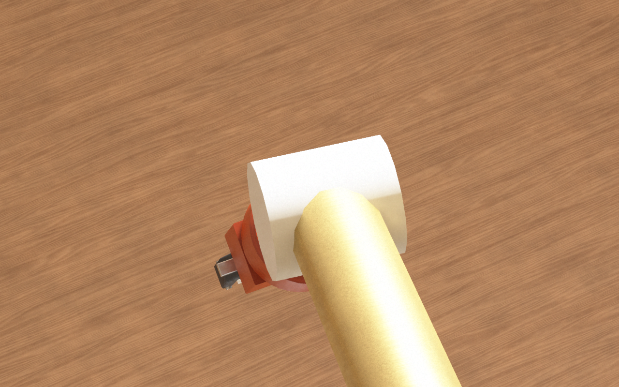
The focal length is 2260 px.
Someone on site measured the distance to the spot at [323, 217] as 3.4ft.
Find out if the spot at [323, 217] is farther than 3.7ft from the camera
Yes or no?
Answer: No.
